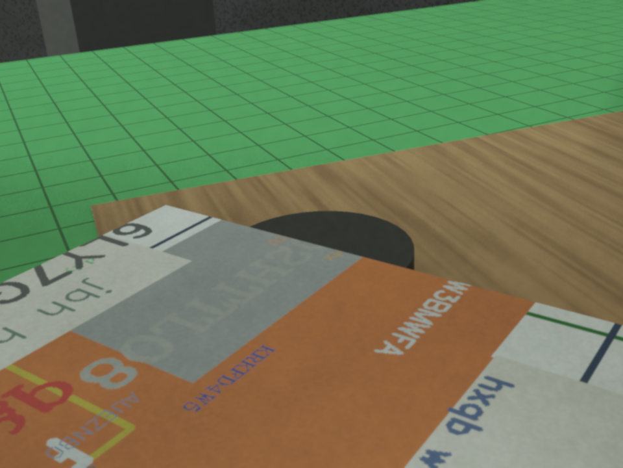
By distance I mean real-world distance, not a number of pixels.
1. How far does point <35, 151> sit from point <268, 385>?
255 mm
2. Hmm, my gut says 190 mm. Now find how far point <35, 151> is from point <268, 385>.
255 mm
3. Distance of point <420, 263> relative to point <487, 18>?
411 mm
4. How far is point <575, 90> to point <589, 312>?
218 mm
